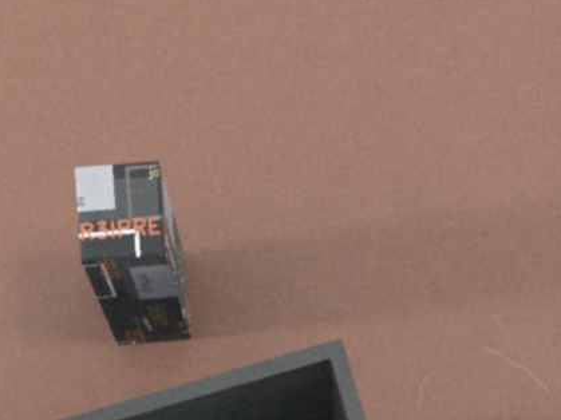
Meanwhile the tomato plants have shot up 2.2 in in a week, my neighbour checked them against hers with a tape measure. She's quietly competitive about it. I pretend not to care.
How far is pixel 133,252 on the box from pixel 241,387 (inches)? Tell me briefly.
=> I'd say 3.7 in.
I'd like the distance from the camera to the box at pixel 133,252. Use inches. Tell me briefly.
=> Somewhere near 46.5 in.
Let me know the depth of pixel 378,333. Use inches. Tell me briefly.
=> Its depth is about 53.2 in.
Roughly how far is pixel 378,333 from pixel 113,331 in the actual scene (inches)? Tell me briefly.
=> Just about 5.6 in.
